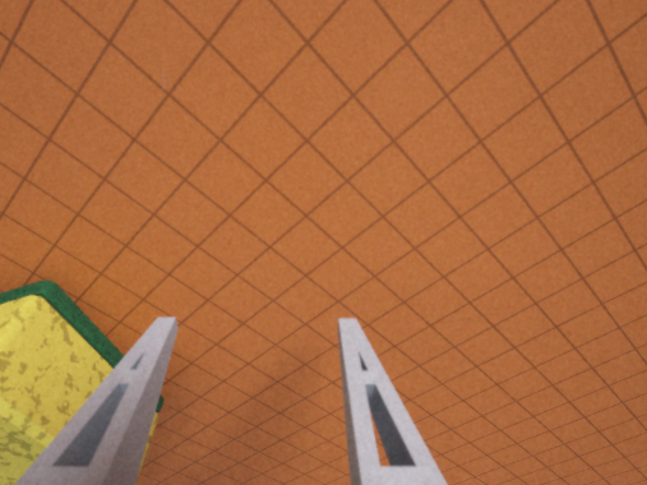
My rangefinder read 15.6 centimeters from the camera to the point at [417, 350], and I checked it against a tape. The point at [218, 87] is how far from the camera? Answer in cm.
10 centimeters

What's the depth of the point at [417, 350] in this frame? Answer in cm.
15.6 centimeters

